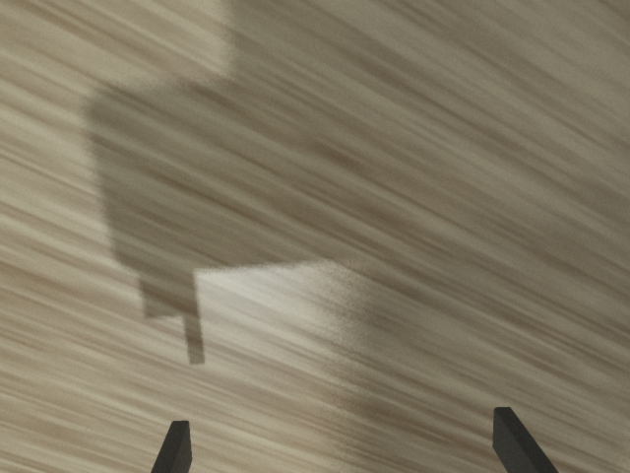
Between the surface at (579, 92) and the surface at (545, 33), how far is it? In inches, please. roughly 0.8in
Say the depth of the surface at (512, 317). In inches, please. 7.6in from the camera.
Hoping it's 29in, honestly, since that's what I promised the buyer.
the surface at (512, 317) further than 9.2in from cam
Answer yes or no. No
